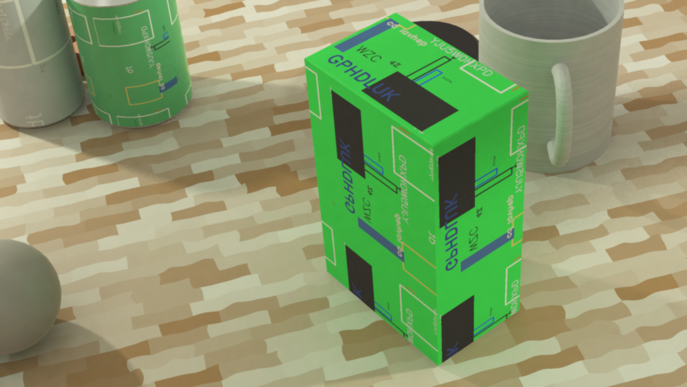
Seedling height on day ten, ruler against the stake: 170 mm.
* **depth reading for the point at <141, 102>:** 832 mm.
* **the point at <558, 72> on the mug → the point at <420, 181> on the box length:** 174 mm.
